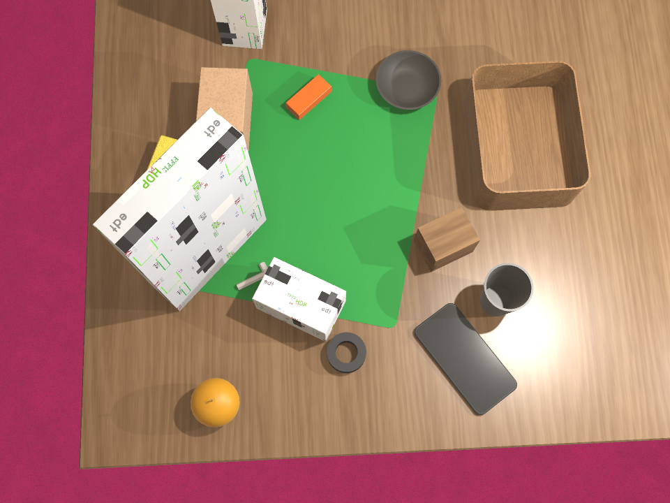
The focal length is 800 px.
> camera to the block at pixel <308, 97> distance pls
1251mm.
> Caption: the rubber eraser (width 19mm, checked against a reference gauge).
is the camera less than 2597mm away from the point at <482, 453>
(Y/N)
Y.
